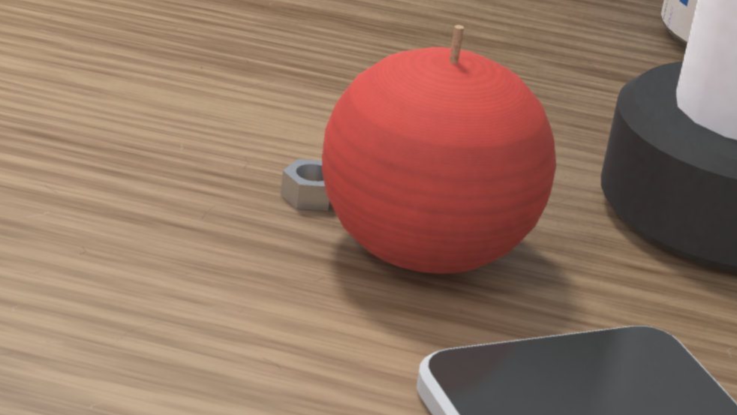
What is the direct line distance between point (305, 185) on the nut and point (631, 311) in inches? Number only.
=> 4
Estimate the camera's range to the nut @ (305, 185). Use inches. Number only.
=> 18.5
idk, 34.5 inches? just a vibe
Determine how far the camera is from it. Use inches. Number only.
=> 18.5
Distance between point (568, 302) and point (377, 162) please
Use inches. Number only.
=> 2.8
